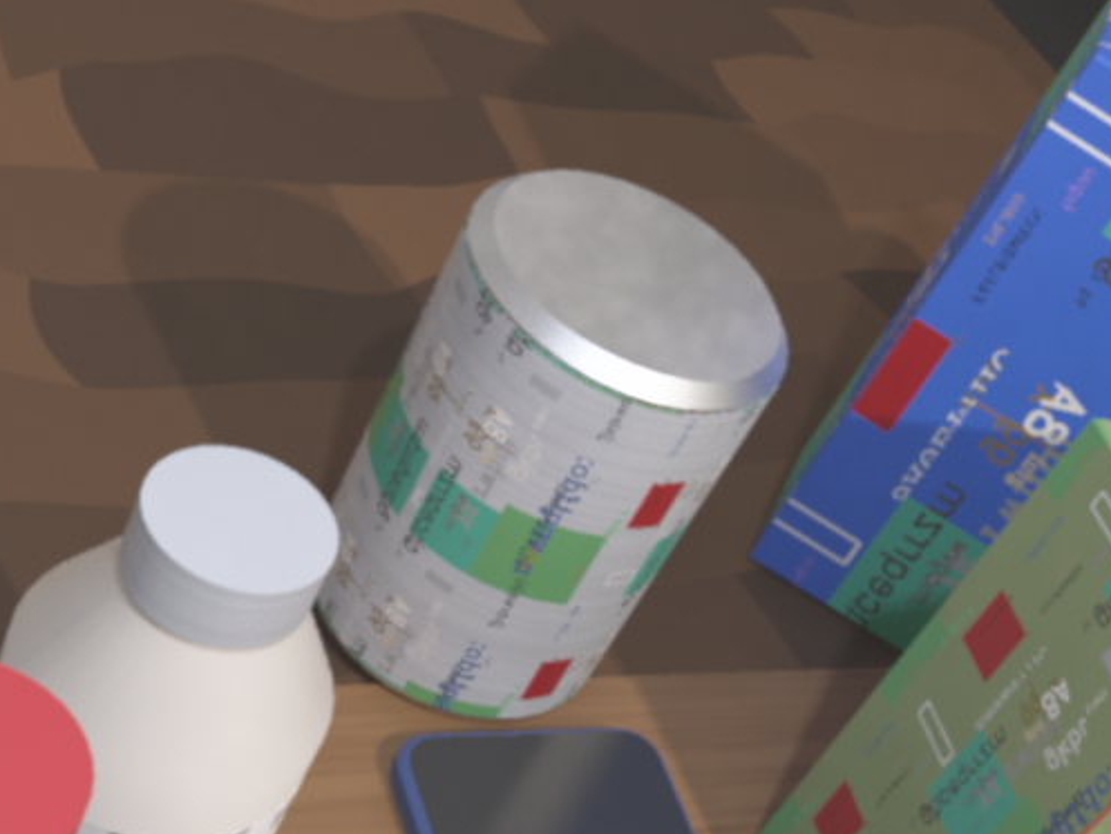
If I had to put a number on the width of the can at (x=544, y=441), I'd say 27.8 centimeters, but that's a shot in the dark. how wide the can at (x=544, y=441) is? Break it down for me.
Distance from the camera ≈ 39.9 cm
Edge pixels: (394, 376), (687, 523)
Apparent size = sqrt((687 - 394)^2 + (523 - 376)^2) = 328 px
Focal length ≈ 1860 px
True size = distance from the camera * apparent size / focal length = 39.9 * 328 / 1860 = 7.0 cm
